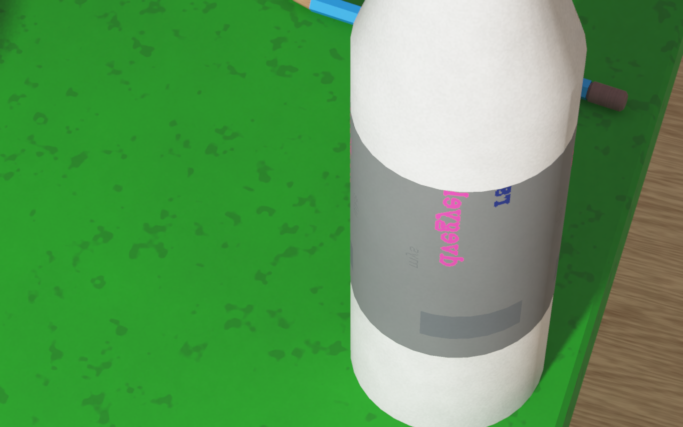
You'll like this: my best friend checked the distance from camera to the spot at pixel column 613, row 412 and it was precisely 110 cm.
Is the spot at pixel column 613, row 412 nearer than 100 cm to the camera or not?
no
